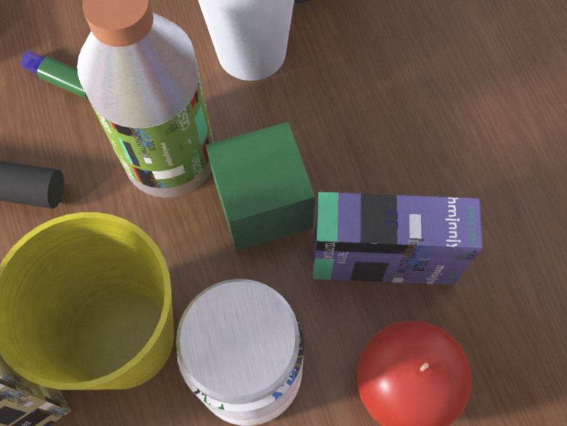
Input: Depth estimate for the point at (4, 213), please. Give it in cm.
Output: 45.4
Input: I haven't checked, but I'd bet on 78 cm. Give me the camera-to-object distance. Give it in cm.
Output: 45.4
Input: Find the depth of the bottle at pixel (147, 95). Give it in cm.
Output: 35.2
